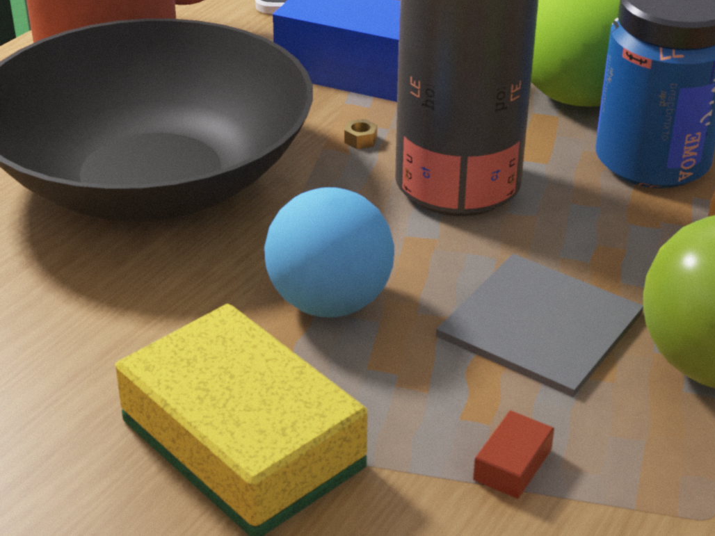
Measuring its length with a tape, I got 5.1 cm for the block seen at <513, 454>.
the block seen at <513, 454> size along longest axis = 5.1 cm.
